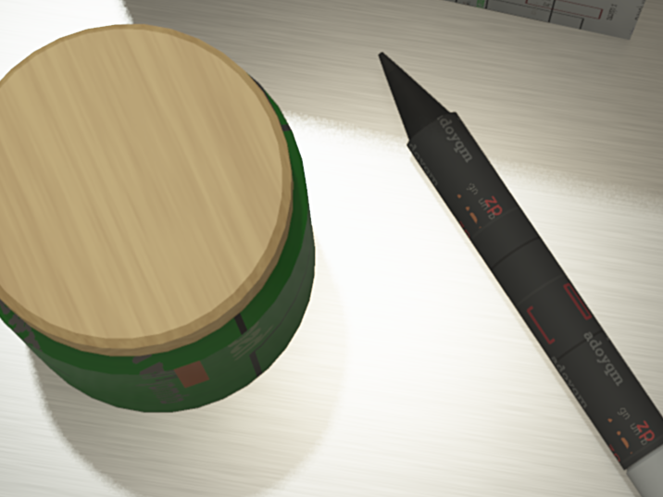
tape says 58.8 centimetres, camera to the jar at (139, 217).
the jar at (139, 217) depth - 58.8 centimetres
